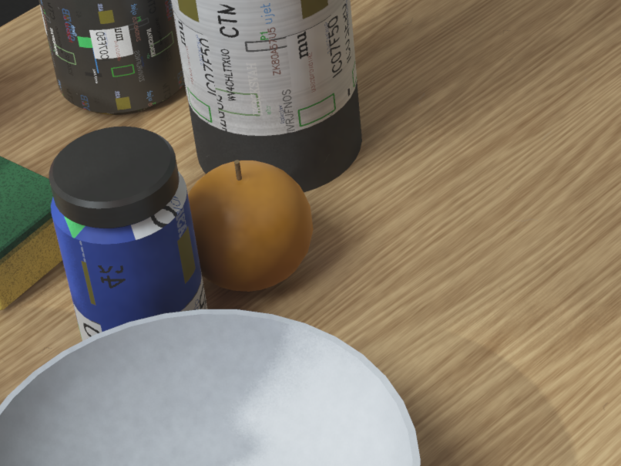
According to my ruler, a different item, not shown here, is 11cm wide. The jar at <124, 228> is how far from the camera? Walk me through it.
Physical span ≈ 5.9 cm
Edges: (58, 243), (190, 211)
Span in pixels = √((190 - 58)² + (243 - 211)²) = 136 px
Focal length ≈ 1710 px
Distance from the camera = focal length · physical span / span in pixels = 1710 · 5.9 / 136 = 74.2 cm
